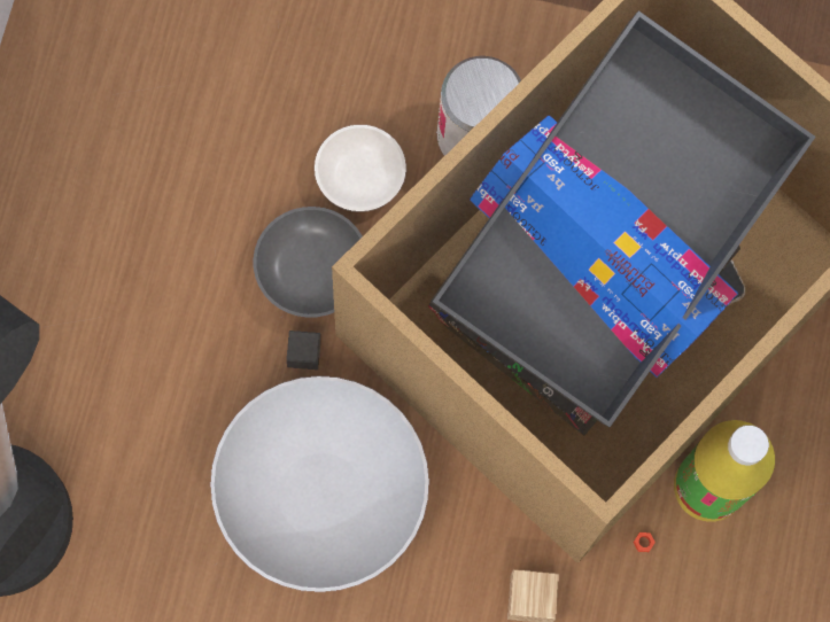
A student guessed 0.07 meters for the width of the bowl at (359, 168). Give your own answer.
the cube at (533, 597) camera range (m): 1.7
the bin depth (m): 1.63
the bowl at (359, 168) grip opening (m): 0.08
